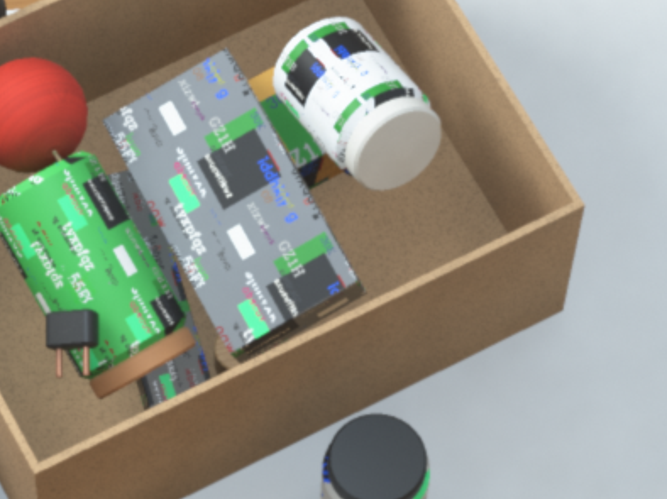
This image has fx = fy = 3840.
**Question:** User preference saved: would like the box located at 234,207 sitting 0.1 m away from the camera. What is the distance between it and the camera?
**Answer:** 2.54 m.

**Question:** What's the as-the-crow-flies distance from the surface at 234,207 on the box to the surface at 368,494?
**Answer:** 0.22 m.

